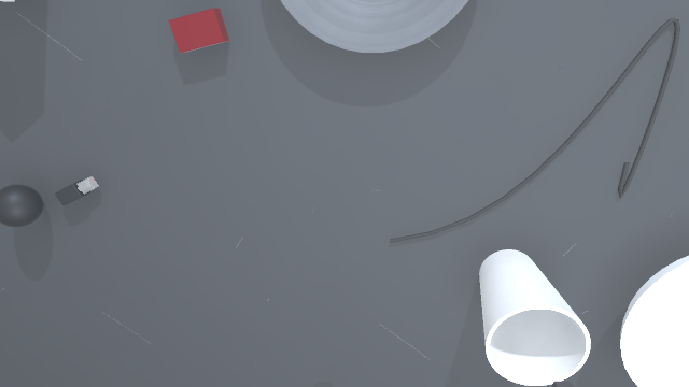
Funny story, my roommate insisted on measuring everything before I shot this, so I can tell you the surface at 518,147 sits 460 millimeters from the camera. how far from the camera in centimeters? 46 cm.
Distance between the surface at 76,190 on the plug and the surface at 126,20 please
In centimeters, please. About 20.8 cm.
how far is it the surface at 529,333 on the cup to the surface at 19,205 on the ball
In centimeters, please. About 58.6 cm.
